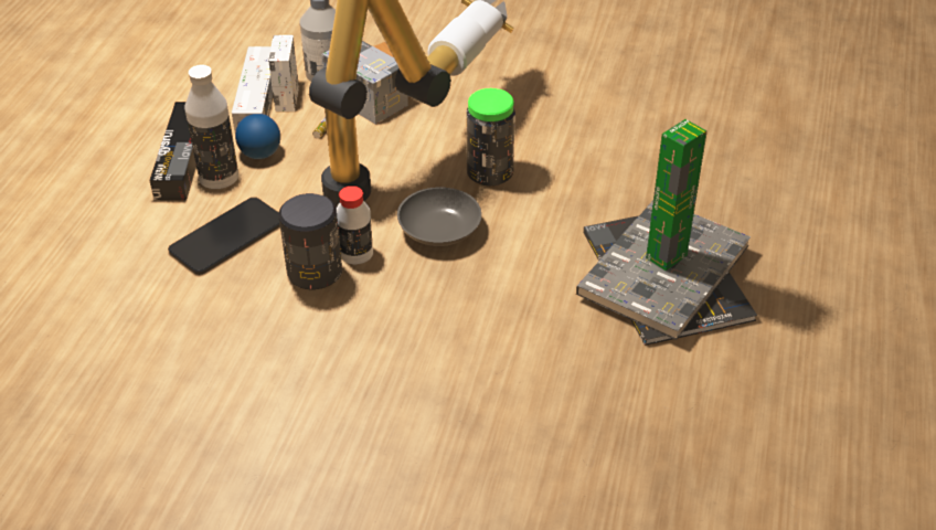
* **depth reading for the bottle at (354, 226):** 5.3 feet
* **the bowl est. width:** 0.4 feet
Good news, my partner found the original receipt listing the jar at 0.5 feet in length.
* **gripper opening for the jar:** 0.2 feet
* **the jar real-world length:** 0.5 feet
